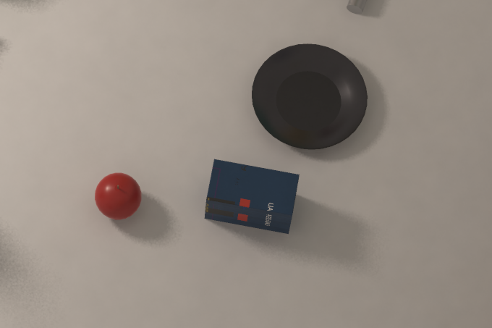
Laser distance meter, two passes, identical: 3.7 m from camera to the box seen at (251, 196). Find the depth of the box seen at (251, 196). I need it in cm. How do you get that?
Distance = 370.0 cm (from the question)
Answer: 370.0 cm
